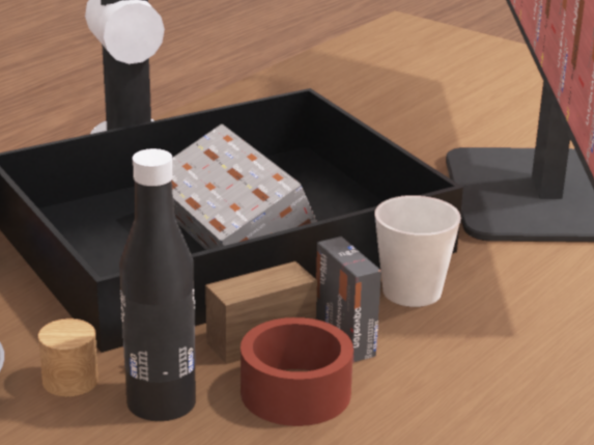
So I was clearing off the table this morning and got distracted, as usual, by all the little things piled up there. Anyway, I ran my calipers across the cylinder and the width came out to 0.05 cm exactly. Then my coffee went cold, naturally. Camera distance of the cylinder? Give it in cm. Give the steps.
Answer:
0.05 cm can't be right, so I'll go by the picture.
True size ≈ 4.7 cm
Edge pixels: (41, 359), (95, 356)
Apparent size = √((95 - 41)² + (359 - 356)²) = 54 px
Focal length ≈ 1350 px
Depth = focal length · true size / apparent size = 1350 · 4.7 / 54 = 117.5 cm
